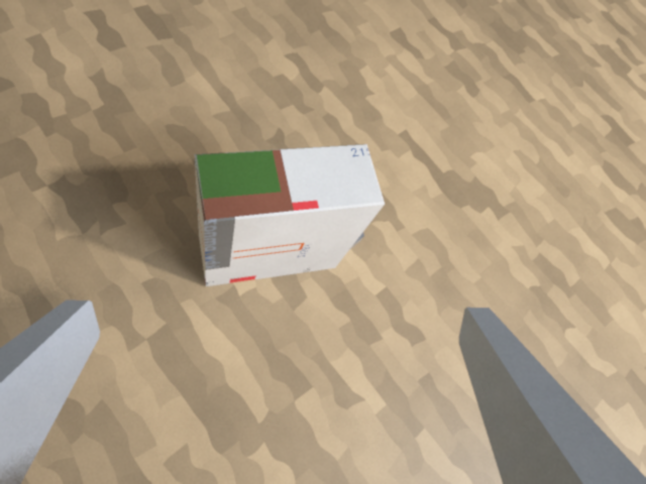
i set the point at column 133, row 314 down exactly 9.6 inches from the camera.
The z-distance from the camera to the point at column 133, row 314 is 9.6 inches.
